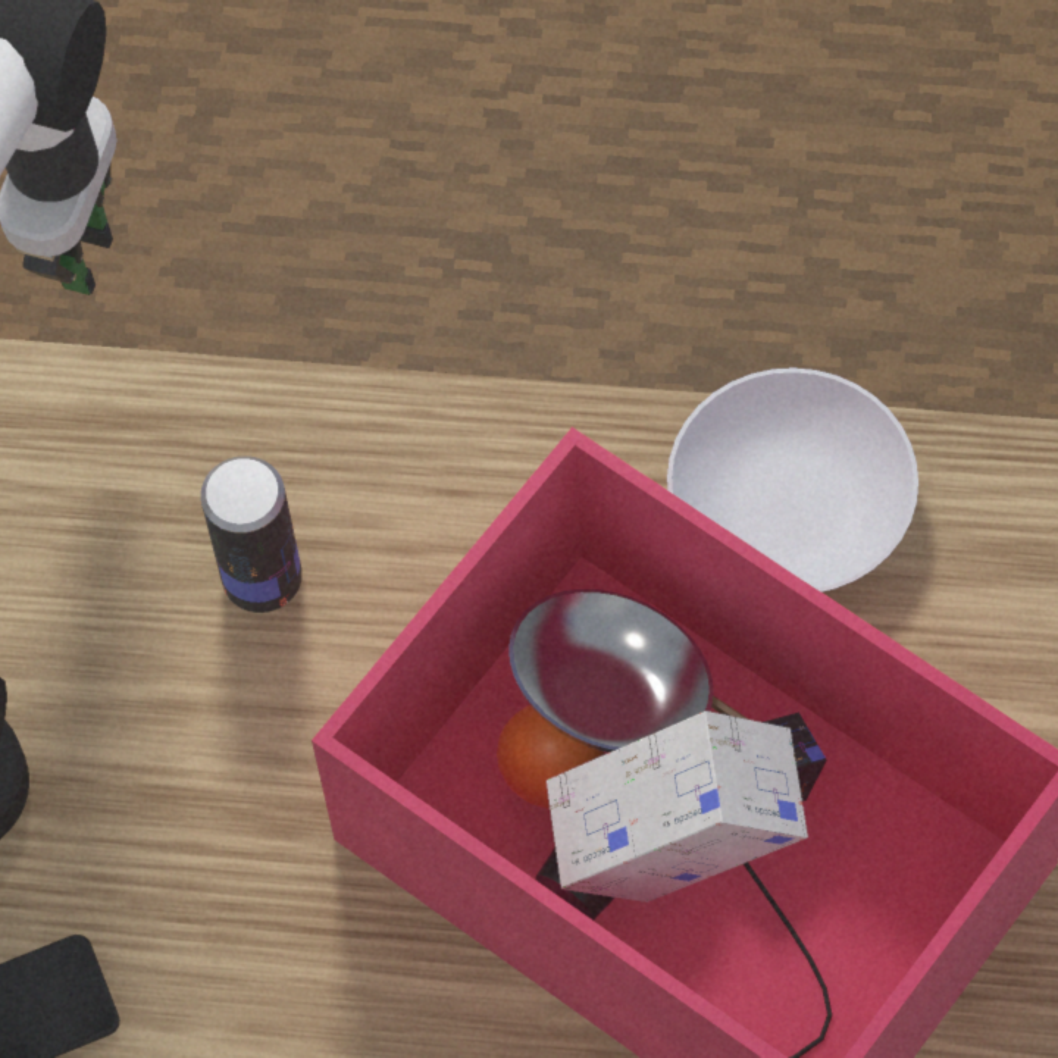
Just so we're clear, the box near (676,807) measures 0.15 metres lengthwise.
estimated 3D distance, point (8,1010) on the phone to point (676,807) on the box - 0.47 metres
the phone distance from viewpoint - 2.48 metres
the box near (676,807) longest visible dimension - 0.15 metres
